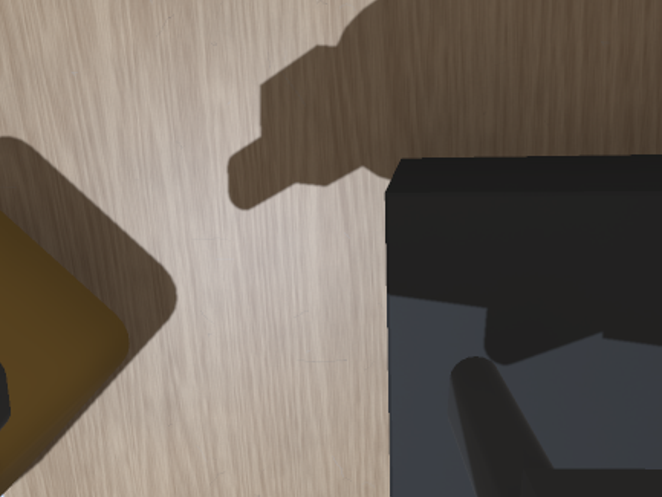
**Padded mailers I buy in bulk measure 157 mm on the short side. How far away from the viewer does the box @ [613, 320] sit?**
~145 mm

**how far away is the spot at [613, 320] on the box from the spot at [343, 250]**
~86 mm

